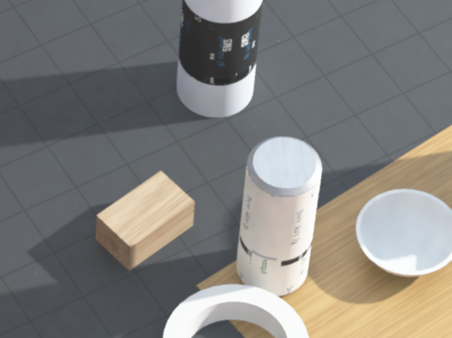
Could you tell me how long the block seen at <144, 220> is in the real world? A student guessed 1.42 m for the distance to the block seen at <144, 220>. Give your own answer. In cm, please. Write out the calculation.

Distance from the camera: about 207.7 cm
Edges: (106, 247), (183, 192)
Size in pixels = sqrt((183 - 106)^2 + (247 - 192)^2) = 95 px
Focal length: about 2790 px
Actual size = distance from the camera * size in pixels / focal length = 207.7 * 95 / 2790 = 7.1 cm
